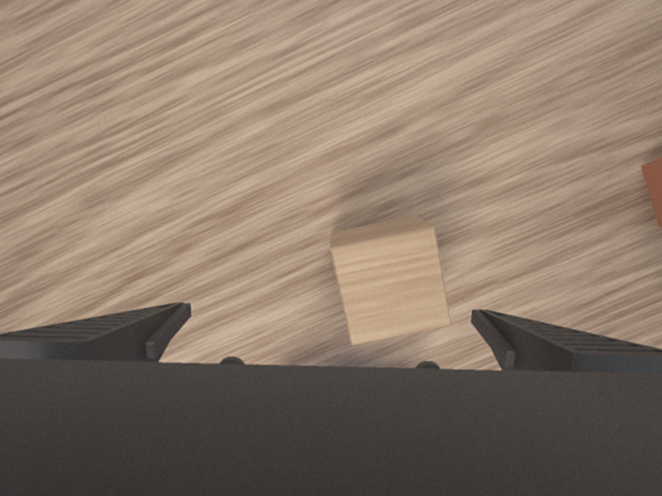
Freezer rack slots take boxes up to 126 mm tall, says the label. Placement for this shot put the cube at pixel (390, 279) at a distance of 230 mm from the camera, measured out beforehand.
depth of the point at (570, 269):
285 mm
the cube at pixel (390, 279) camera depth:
230 mm
